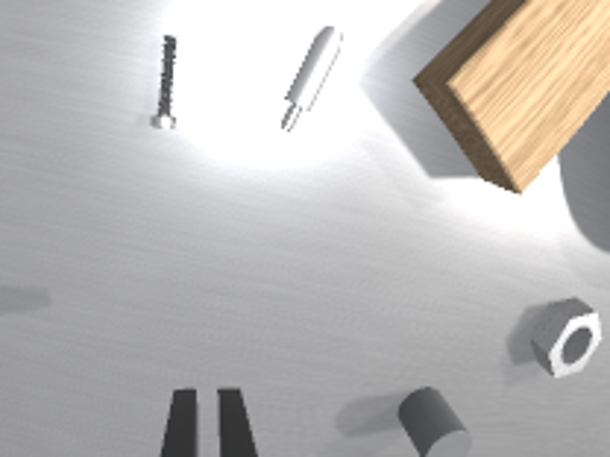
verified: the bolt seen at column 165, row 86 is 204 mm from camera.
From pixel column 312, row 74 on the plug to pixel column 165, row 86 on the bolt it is 65 mm.
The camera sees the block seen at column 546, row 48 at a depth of 210 mm.
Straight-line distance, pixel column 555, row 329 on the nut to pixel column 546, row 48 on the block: 175 mm.
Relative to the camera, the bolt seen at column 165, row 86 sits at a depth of 204 mm.
